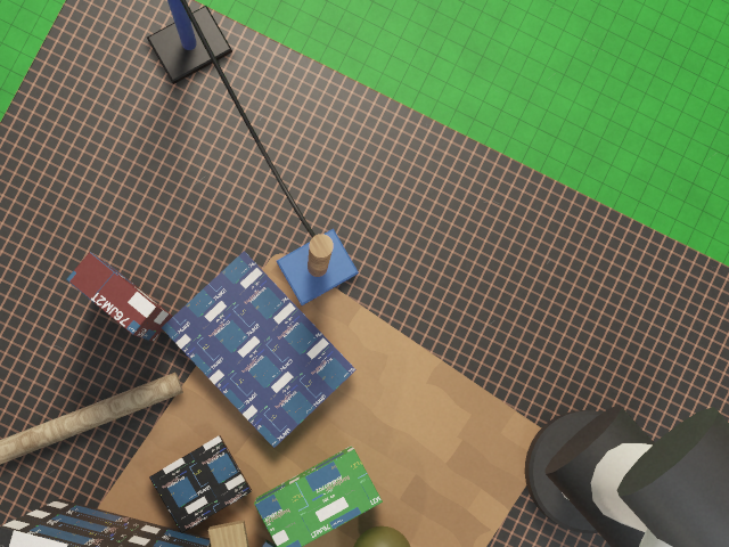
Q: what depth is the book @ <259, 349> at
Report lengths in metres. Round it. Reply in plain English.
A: I'd estimate 1.44 m.
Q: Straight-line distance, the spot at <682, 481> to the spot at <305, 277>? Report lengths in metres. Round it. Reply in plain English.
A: Estimated: 0.6 m.
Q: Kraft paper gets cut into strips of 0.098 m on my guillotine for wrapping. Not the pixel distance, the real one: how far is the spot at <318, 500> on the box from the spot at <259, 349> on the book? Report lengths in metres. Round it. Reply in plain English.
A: It comes to 0.18 m.
